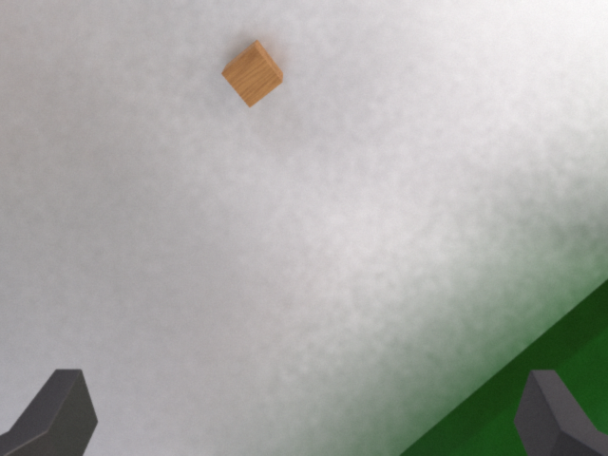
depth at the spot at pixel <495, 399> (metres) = 0.662
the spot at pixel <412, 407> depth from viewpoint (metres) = 0.564
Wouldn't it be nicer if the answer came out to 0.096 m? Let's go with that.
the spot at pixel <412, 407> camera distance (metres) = 0.564
